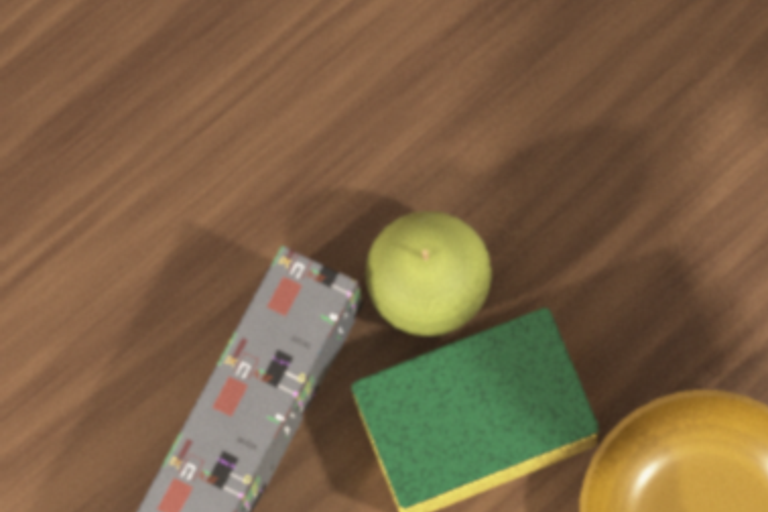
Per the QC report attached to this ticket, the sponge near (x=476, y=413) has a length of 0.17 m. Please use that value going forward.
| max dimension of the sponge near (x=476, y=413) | 0.17 m. |
